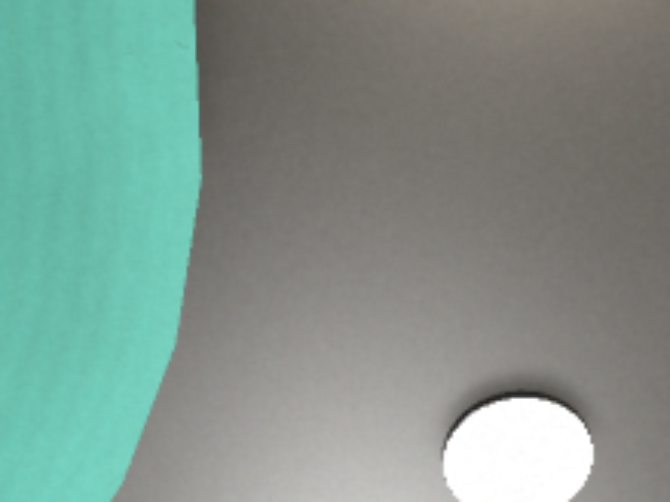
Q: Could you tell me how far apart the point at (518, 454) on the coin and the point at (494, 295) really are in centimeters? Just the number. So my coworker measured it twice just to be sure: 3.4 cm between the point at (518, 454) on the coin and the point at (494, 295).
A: 3.4
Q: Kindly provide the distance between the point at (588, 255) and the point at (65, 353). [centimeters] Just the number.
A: 9
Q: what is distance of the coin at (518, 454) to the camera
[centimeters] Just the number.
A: 23.9
